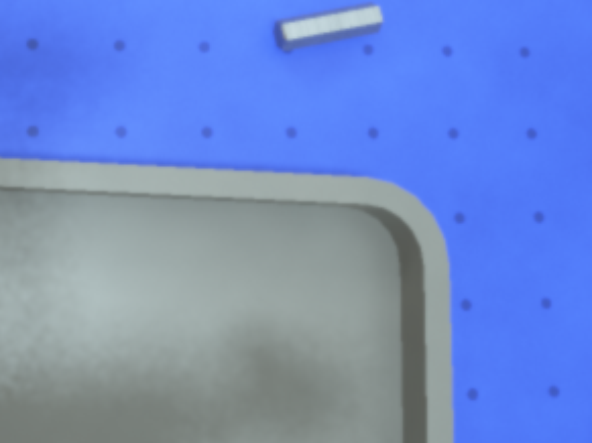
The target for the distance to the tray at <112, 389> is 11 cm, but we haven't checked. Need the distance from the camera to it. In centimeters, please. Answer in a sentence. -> The depth is 25.8 cm.
